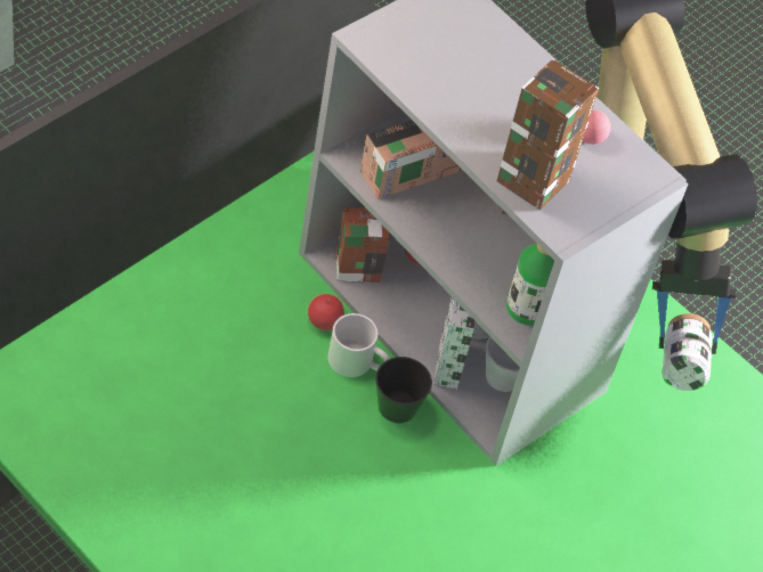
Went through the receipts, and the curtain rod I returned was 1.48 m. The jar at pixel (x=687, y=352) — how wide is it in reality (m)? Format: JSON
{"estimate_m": 0.07}
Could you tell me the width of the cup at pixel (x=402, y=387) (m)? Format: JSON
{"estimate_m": 0.09}
